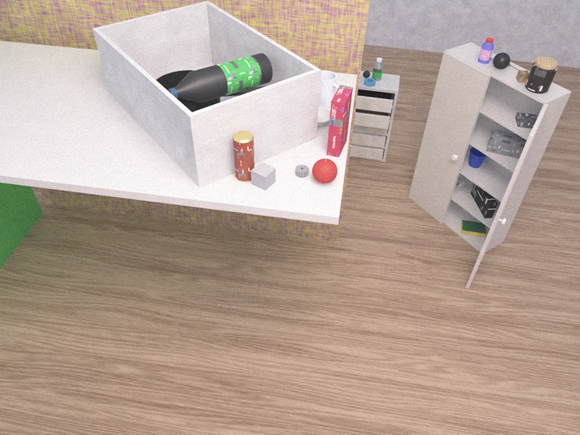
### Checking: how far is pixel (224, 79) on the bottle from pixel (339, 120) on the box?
0.34 m

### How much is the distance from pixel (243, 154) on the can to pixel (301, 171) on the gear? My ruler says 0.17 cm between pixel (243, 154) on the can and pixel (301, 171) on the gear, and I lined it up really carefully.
About 0.17 m, going by the photo. Is 0.17 cm a typo?

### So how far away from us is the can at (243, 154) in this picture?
1.28 m

